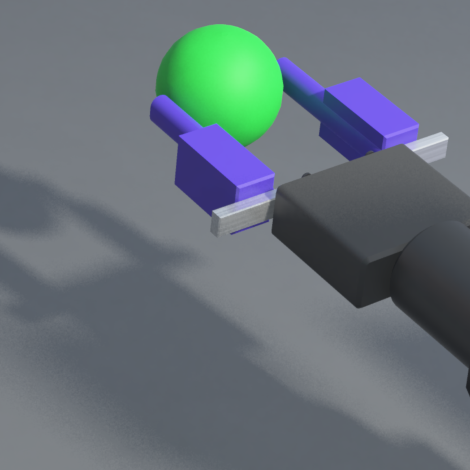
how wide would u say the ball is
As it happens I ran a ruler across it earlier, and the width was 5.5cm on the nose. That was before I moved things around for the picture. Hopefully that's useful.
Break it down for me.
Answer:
True size ≈ 5.5 cm (your figure)
Answer: 5.5 cm
